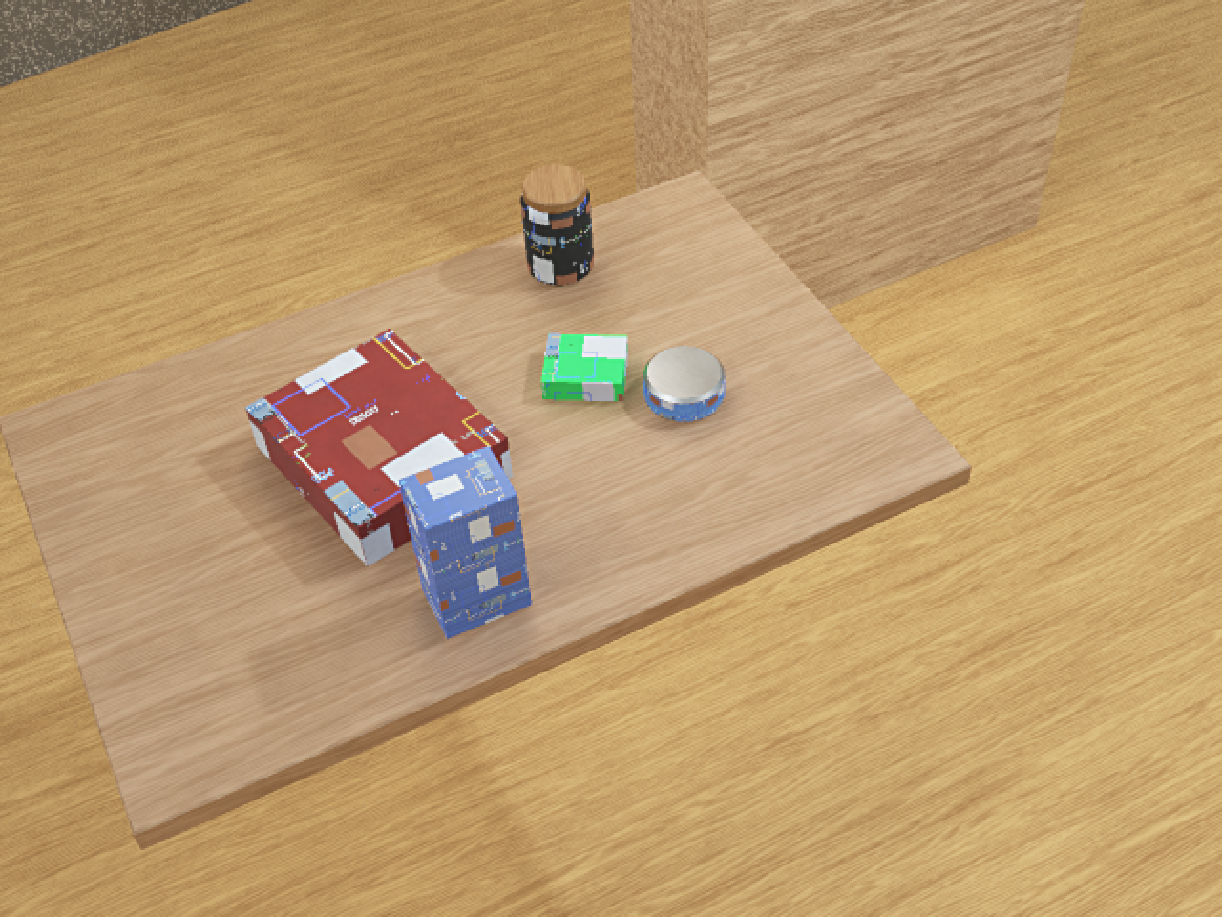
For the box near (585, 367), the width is 0.3 ft.
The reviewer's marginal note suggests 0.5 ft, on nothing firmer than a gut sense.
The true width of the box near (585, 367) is 0.3 ft.
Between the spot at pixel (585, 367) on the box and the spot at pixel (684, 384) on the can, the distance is 0.4 ft.
